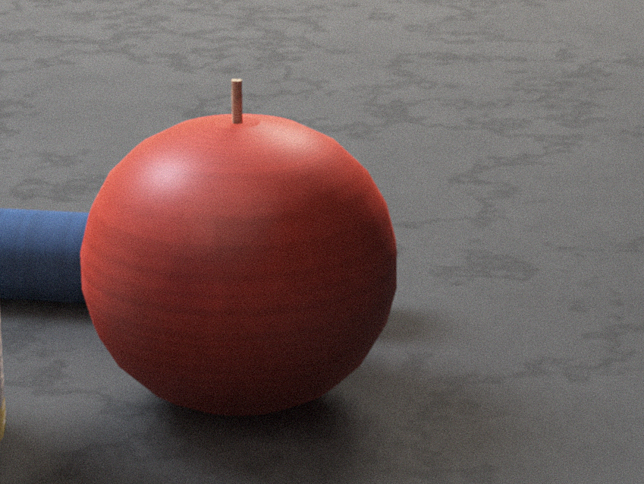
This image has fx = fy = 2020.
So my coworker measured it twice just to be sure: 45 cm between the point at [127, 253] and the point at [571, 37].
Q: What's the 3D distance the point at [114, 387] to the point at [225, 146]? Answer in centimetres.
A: 7.6 cm
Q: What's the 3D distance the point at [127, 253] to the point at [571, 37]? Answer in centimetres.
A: 45 cm
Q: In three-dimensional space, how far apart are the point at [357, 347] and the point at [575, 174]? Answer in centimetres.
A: 22.6 cm
